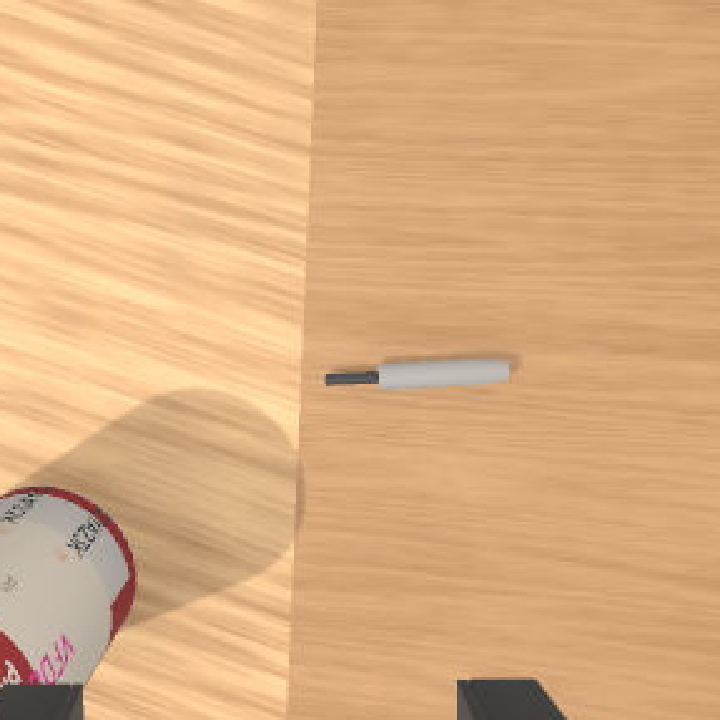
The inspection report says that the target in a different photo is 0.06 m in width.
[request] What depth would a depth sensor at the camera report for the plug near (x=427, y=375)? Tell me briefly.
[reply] Around 0.322 m.
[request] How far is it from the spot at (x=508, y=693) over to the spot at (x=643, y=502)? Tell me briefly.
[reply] They're about 0.233 m apart.
